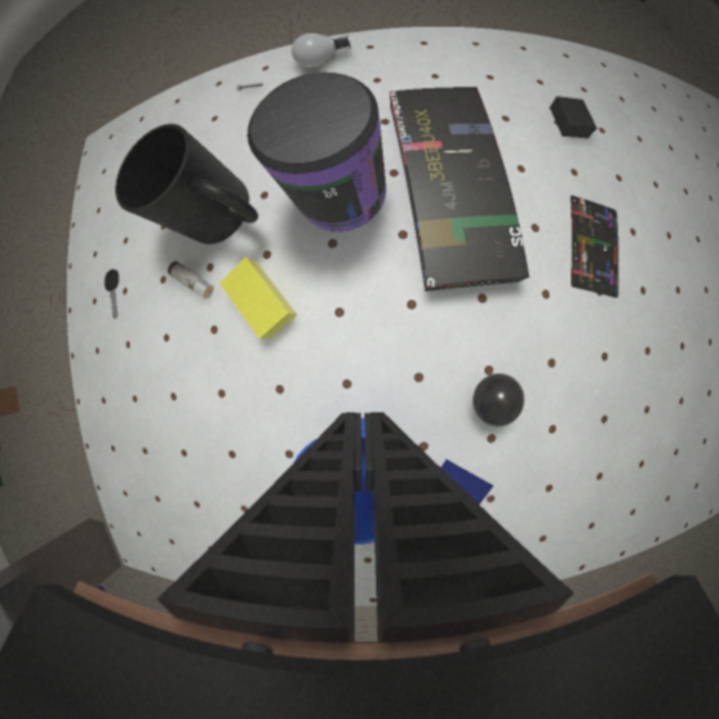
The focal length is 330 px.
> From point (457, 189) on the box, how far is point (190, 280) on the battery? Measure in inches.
9 in
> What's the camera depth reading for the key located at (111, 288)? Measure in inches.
10.9 in
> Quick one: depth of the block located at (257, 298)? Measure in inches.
9.4 in
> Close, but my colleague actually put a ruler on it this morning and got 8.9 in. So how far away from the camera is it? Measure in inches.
8.9 in
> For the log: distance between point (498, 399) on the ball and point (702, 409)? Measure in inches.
10.6 in
